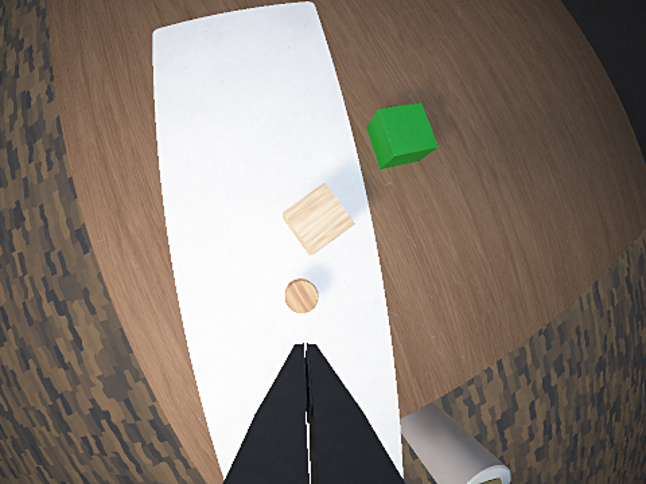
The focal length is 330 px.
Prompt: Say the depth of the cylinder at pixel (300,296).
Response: 30.5 cm

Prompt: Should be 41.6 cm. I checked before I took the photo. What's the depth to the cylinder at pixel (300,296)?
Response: 41.6 cm

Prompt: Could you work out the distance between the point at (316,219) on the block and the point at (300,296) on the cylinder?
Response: 9.9 cm

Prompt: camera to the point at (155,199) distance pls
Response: 43.4 cm

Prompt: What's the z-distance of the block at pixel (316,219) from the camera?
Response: 39.6 cm

